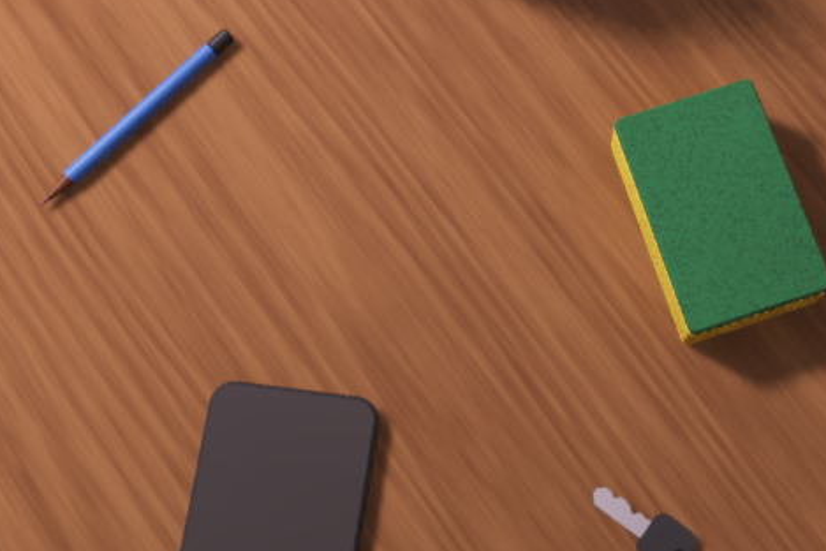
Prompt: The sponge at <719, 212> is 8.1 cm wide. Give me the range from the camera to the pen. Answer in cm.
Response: Roughly 70.6 cm

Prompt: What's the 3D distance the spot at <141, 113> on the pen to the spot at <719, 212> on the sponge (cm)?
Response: Roughly 32 cm

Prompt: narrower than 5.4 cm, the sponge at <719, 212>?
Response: No

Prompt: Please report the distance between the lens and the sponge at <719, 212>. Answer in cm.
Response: Roughly 65.8 cm

